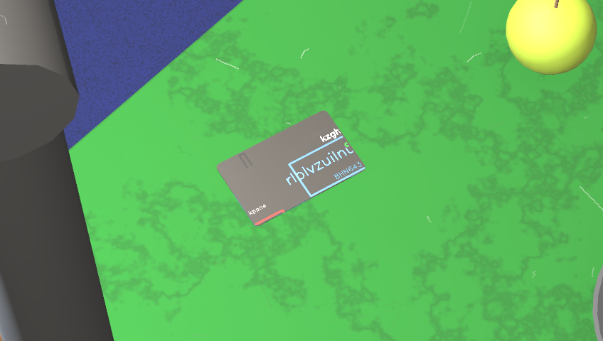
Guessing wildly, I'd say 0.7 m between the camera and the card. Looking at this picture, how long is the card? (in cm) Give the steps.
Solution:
Distance ≈ 134.4 cm
Opposite edges: (235, 196), (345, 138)
Span in the image = √((345 − 235)² + (196 − 138)²) = 124 px
Focal length ≈ 2020 px
Real span = distance × span in the image ÷ focal length = 134.4 × 124 ÷ 2020 = 8.3 cm
